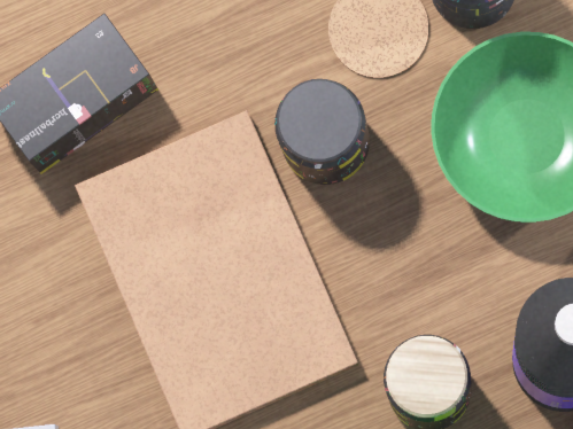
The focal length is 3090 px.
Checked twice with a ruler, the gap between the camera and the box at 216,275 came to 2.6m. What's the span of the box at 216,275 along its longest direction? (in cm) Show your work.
Depth = 260.0 cm (given)
Edge pixels: (160, 148), (271, 403)
Span in the image = √((271 - 160)² + (403 - 148)²) = 278 px
Physical span = depth · span in the image / focal length = 260.0 · 278 / 3090 = 23.4 cm
